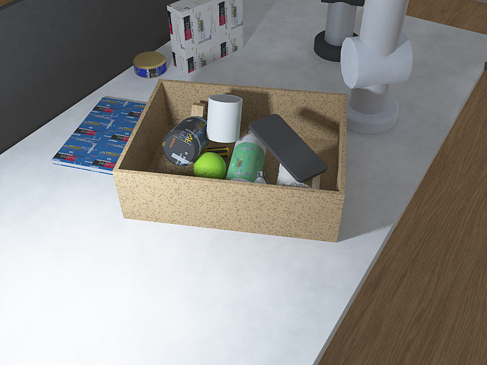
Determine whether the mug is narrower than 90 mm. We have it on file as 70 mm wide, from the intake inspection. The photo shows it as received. Yes.
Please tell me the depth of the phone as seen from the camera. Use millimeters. The phone has a depth from the camera of 1051 mm.
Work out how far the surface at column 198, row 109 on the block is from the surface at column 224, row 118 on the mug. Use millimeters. Going straight from the surface at column 198, row 109 on the block to the surface at column 224, row 118 on the mug covers 114 mm.
